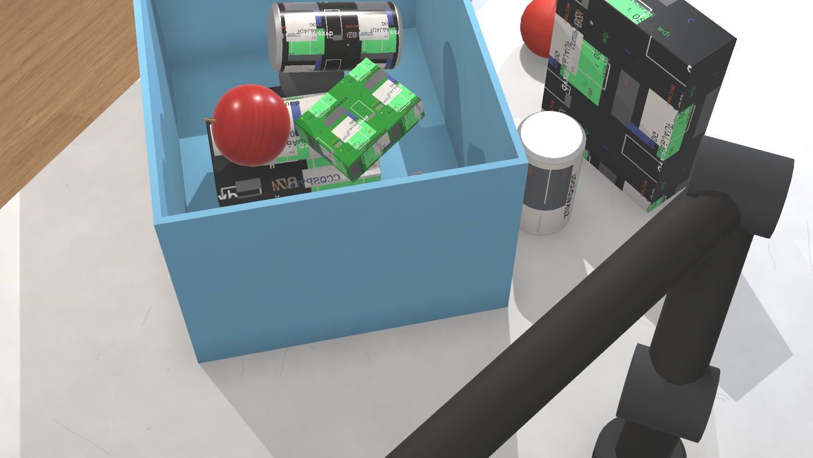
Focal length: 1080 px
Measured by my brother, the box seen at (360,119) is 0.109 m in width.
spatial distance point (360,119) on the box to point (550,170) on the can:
0.208 m
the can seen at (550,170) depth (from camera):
1.131 m
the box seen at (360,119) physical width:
0.109 m
